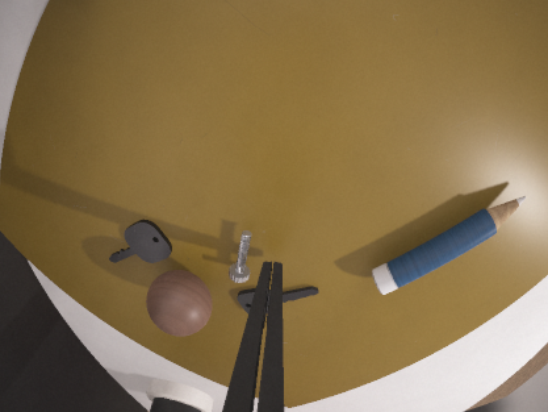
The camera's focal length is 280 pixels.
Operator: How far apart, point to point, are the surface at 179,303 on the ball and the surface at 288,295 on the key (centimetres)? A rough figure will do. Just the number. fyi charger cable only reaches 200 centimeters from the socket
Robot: 7
